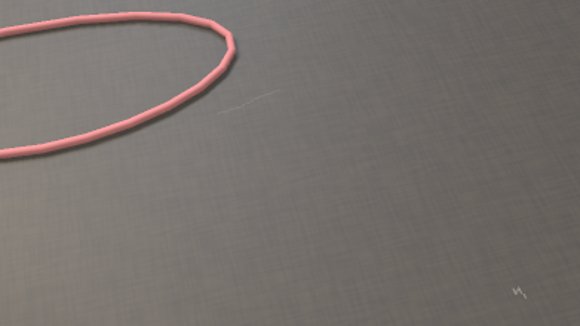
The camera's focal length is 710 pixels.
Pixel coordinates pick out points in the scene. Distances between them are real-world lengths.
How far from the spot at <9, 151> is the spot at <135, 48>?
8.4 centimetres

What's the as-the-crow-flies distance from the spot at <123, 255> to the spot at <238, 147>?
7.3 centimetres

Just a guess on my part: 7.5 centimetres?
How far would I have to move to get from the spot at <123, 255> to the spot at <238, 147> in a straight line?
7.3 centimetres

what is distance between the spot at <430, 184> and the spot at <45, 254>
17.2 centimetres

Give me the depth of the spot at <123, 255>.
30 centimetres

